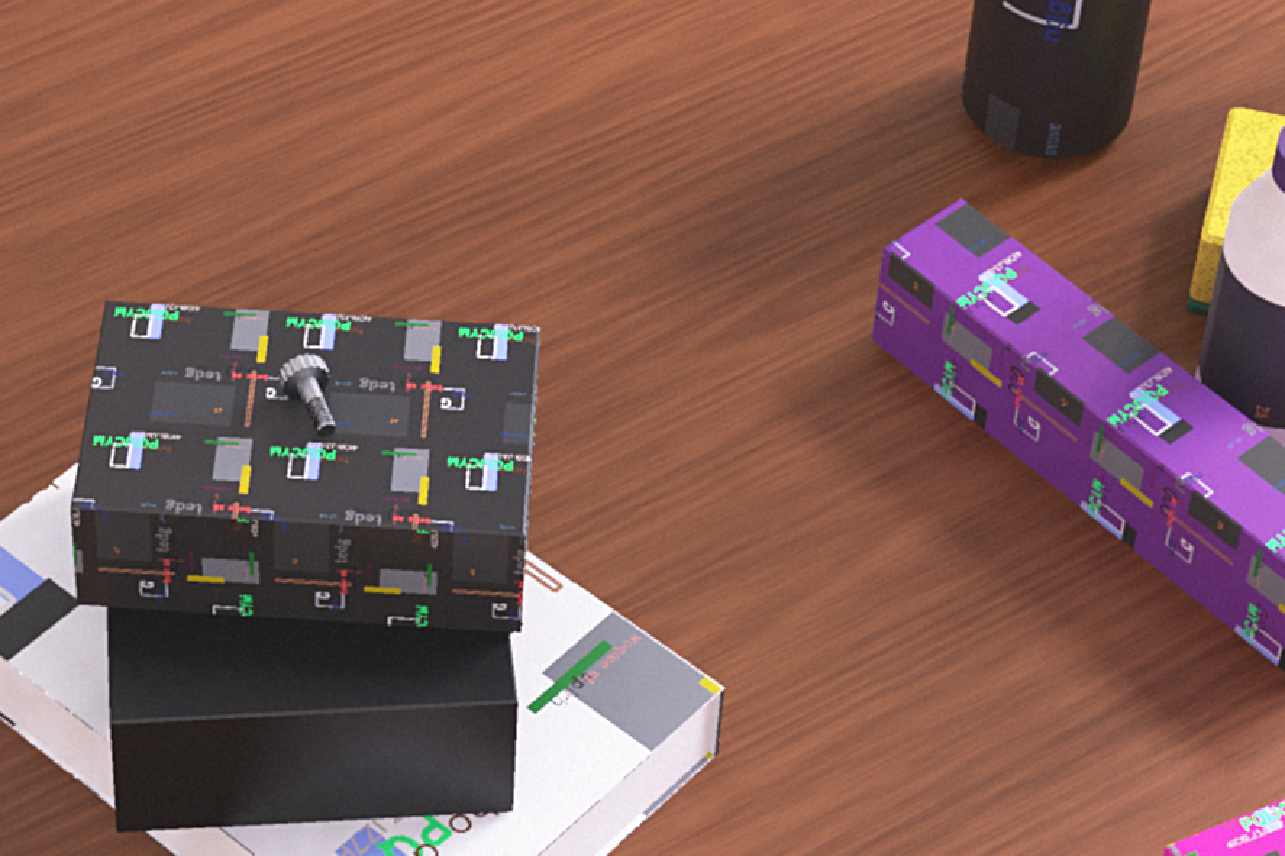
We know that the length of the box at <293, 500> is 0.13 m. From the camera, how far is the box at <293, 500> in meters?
1.21
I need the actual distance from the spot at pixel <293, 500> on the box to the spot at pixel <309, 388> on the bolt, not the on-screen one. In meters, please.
0.04
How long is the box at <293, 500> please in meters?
0.13
